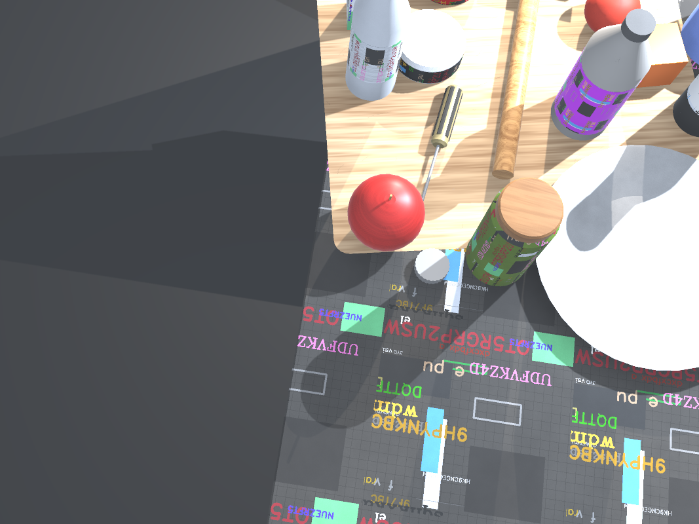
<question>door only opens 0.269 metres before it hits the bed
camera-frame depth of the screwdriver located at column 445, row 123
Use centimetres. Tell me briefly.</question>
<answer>It's about 100.8 centimetres away.</answer>
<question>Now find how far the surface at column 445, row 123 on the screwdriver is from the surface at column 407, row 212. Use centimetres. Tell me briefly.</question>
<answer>About 15.2 centimetres, straight-line.</answer>
